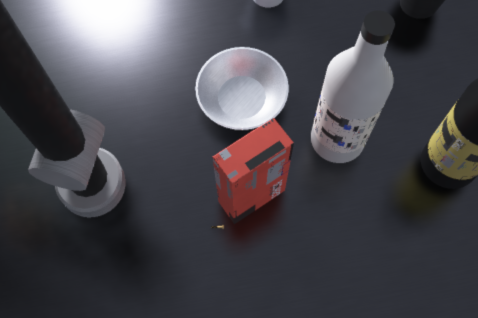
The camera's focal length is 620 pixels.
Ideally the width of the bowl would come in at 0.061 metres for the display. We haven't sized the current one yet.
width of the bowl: 0.132 metres
